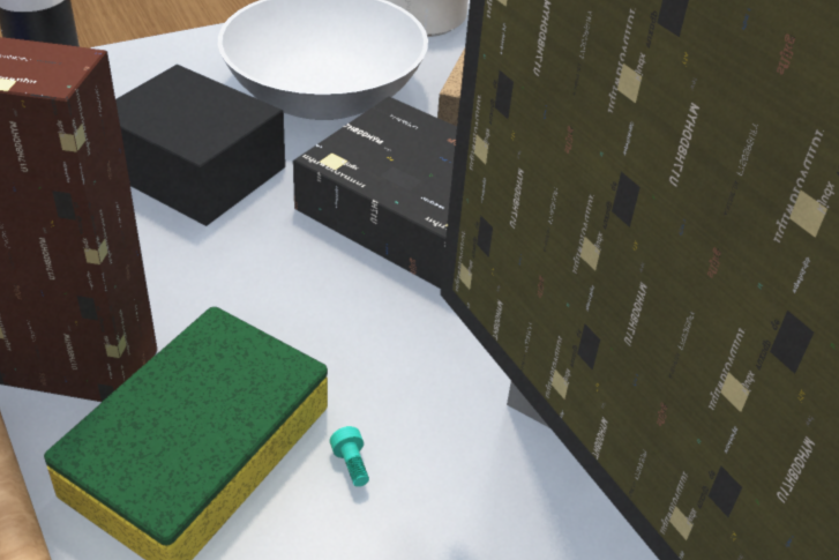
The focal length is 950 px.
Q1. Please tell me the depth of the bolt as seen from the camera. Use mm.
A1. 439 millimeters.

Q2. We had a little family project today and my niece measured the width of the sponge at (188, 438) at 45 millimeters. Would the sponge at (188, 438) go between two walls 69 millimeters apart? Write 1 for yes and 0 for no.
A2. 1

